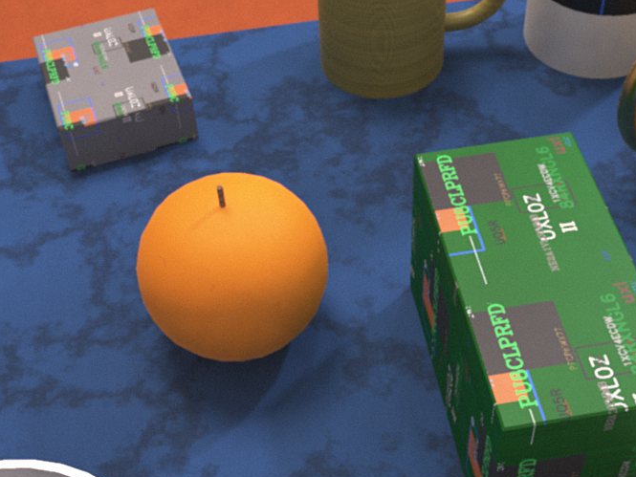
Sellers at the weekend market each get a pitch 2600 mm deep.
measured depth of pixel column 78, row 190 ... 521 mm.
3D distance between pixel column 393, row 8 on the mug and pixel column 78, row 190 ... 180 mm.
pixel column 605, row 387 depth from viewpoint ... 331 mm.
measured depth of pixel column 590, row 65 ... 554 mm.
